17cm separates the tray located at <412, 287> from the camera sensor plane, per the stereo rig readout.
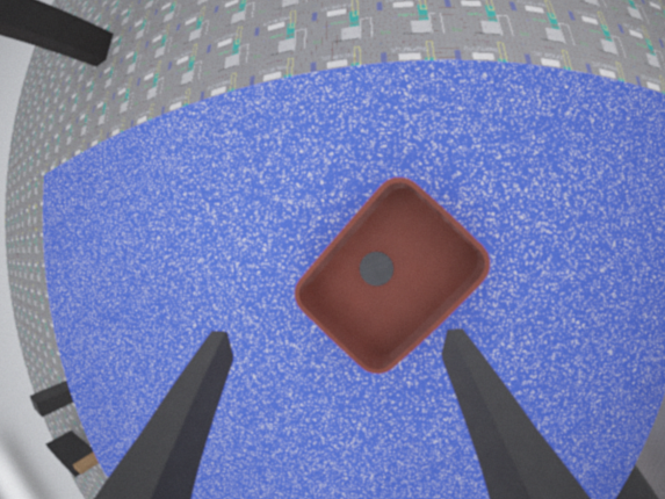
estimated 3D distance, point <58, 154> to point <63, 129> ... 16cm
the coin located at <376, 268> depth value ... 17cm
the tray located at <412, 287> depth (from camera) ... 17cm
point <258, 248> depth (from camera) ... 20cm
